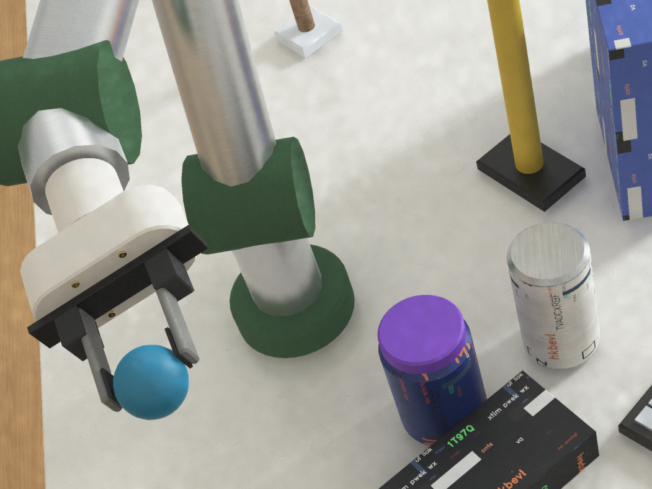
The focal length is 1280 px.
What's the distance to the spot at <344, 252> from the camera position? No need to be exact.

1.22 meters

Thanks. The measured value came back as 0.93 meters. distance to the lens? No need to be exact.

0.93 meters

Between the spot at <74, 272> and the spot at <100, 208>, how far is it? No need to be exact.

0.03 meters

